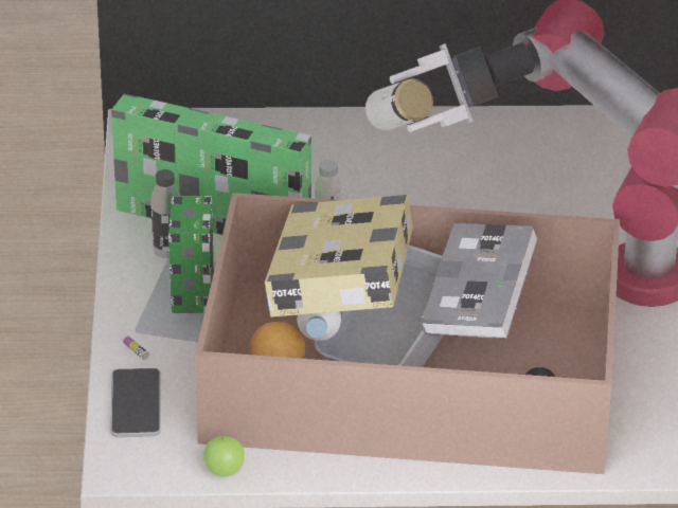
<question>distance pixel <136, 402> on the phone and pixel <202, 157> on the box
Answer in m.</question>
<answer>0.47 metres.</answer>
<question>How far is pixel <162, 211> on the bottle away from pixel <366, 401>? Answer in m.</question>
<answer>0.57 metres.</answer>
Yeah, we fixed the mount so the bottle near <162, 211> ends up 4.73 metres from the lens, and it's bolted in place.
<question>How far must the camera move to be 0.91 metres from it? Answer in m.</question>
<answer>3.82 metres.</answer>
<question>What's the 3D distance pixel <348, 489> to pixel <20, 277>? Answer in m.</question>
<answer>1.69 metres.</answer>
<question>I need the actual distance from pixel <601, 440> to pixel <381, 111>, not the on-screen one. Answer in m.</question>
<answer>0.72 metres.</answer>
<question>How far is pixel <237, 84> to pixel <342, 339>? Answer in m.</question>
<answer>0.73 metres.</answer>
